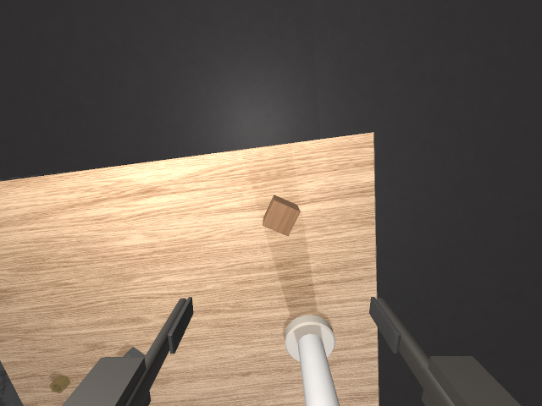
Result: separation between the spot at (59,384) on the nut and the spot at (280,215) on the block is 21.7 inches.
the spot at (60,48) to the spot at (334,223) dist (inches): 64.4
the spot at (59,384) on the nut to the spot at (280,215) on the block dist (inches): 21.7
